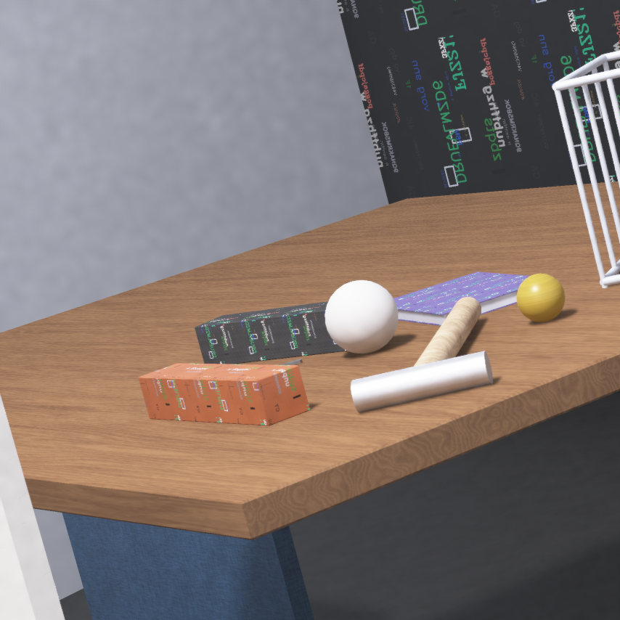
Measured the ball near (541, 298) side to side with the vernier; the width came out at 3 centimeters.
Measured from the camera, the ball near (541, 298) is 154 centimeters away.
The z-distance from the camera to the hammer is 140 centimeters.
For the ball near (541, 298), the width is 3 centimeters.
